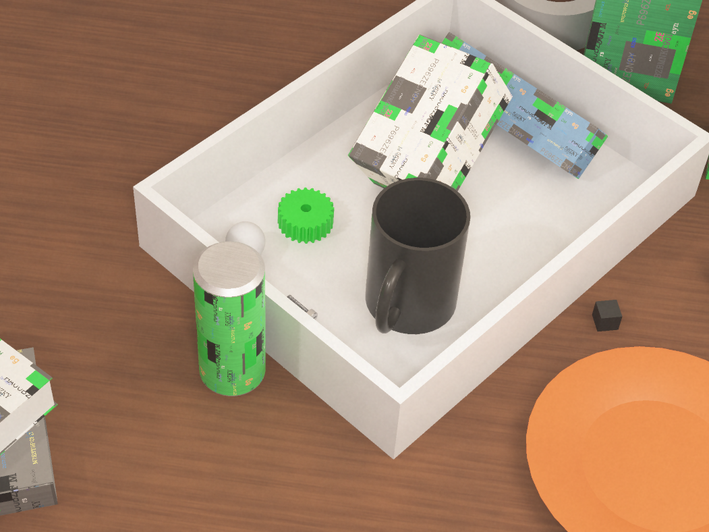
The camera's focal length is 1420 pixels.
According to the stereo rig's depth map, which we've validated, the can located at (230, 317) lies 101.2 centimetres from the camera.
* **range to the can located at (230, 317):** 101.2 centimetres
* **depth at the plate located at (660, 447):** 107.5 centimetres
